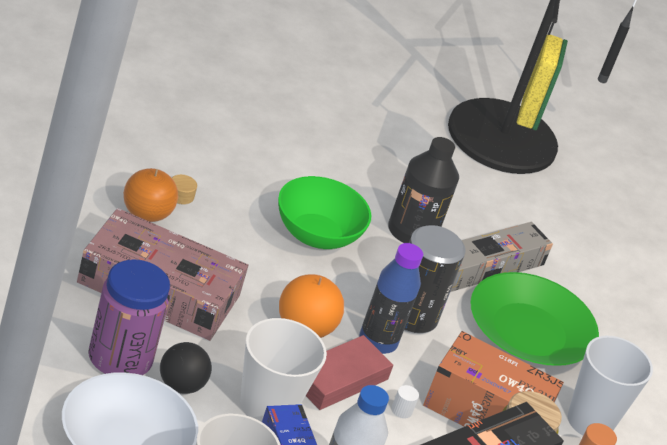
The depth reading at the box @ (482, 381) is 2.07m.
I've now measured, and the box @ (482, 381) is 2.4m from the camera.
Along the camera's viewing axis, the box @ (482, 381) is 2.4m out.
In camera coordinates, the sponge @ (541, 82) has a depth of 2.63m.
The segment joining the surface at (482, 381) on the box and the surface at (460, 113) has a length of 0.69m.
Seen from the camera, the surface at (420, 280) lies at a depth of 2.49m.
